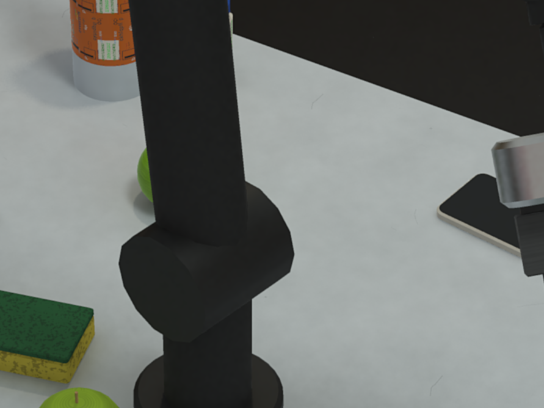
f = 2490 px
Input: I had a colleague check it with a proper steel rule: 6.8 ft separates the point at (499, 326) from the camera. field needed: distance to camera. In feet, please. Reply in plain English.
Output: 6.8 ft from the camera.
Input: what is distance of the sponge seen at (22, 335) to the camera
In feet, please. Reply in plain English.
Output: It's 6.6 ft away.
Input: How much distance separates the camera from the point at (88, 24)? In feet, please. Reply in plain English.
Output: 7.5 ft from the camera.
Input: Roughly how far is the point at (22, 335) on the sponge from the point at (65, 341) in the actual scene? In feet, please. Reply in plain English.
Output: It comes to 0.1 ft.
